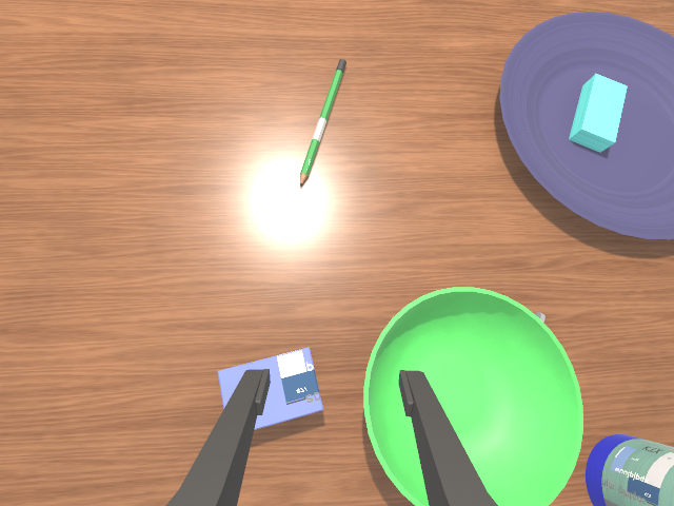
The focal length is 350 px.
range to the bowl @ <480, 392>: 26.2 centimetres.
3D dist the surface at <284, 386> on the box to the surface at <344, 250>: 11.3 centimetres.
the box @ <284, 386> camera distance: 23.3 centimetres.
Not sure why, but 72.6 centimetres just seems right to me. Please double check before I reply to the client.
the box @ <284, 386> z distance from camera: 23.3 centimetres.
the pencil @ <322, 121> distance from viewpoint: 30.9 centimetres.
